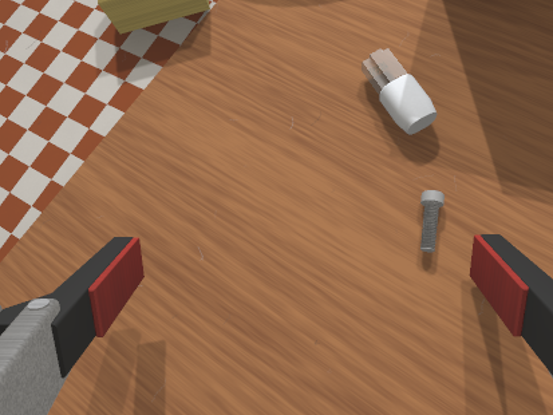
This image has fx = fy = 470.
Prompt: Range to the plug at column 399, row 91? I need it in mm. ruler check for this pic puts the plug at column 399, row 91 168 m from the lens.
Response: I think there's been a mix-up: it looks like 168mm, not 168 m.

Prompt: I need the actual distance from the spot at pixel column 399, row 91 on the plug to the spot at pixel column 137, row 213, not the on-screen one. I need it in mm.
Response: 111mm.

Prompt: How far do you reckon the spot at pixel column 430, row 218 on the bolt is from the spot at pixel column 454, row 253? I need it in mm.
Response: 15mm.

